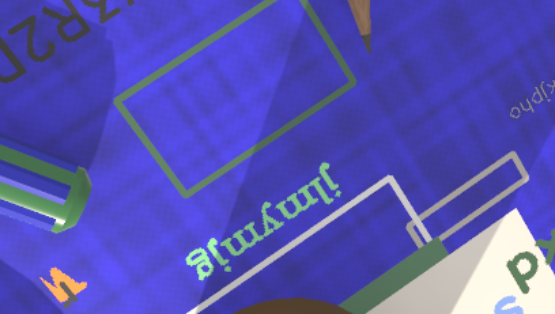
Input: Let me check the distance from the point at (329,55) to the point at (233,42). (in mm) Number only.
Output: 26
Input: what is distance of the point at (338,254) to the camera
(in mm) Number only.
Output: 254
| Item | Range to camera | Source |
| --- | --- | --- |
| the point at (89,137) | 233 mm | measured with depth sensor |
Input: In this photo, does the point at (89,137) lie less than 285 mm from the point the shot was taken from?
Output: Yes.
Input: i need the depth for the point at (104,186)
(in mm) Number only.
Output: 237
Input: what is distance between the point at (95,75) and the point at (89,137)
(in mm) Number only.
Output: 16
